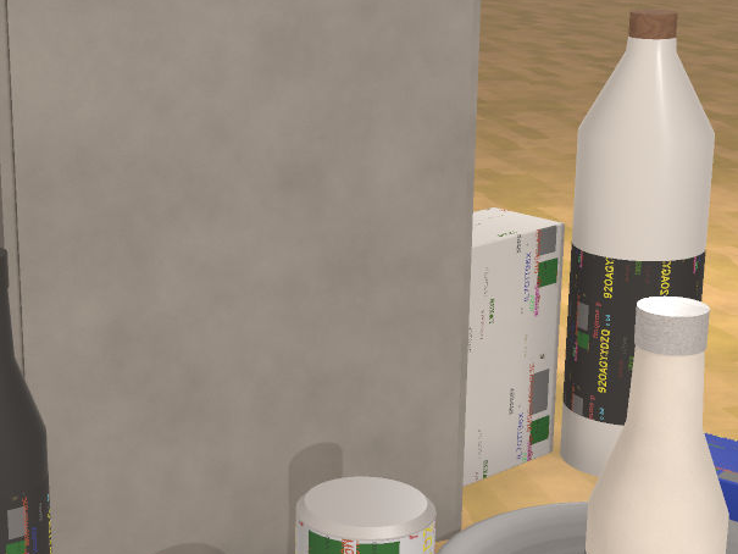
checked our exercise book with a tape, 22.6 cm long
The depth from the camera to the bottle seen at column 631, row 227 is 103.1 cm.
